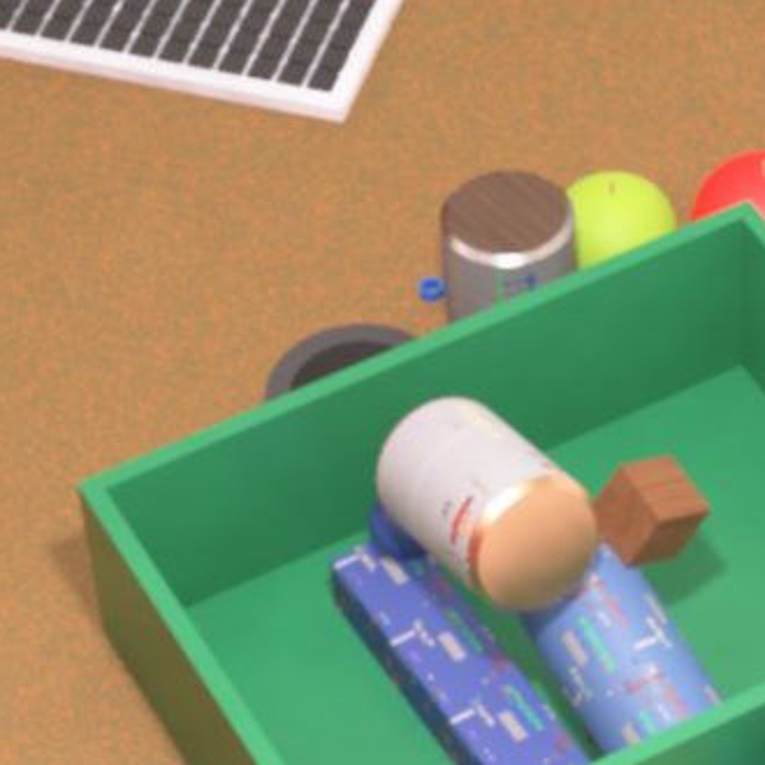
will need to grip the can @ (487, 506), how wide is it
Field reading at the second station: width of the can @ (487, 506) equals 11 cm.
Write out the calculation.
Actual size ≈ 11.0 cm (given)
There's nothing to calculate: the width is 11.0 cm.
